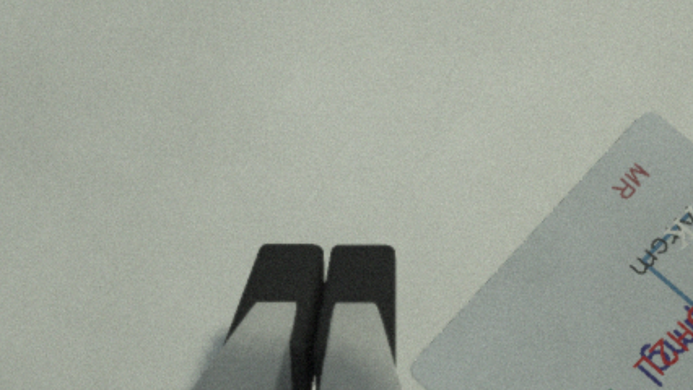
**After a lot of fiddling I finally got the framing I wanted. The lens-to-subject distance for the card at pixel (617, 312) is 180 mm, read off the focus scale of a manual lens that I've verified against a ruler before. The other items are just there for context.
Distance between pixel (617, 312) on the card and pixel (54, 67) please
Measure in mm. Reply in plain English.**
182 mm

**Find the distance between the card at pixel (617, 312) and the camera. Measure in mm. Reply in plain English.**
Depth: 180 mm.

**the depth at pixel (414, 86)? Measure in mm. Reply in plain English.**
191 mm from the camera.

